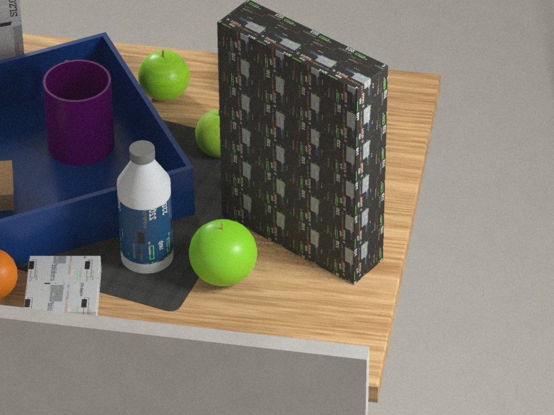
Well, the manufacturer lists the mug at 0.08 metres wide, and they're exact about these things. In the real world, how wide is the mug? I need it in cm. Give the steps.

Actual span ≈ 8.0 cm, as given
There's nothing to calculate: the width is 8.0 cm.
